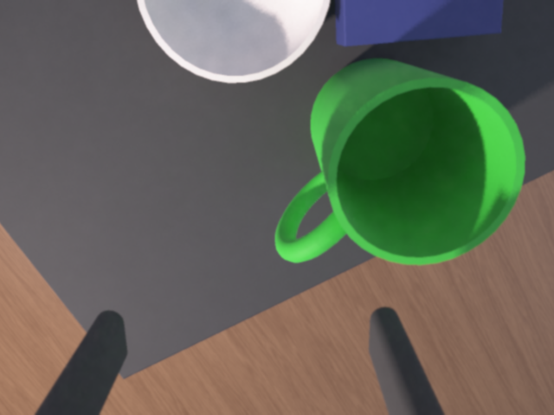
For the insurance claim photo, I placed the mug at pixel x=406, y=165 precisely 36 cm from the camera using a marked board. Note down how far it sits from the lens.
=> 36 cm
